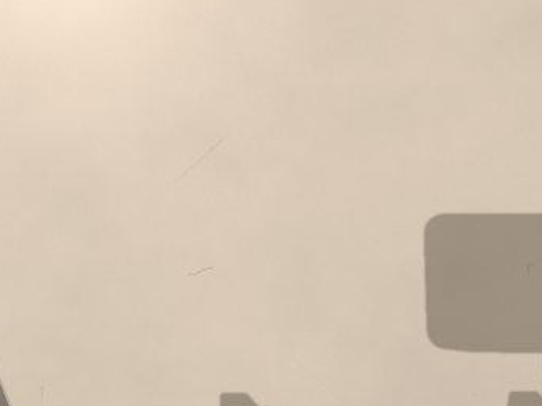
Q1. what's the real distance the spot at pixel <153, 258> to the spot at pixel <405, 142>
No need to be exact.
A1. 9 centimeters.

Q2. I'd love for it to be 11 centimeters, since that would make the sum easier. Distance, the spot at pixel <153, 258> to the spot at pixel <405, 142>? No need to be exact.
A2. 9 centimeters.

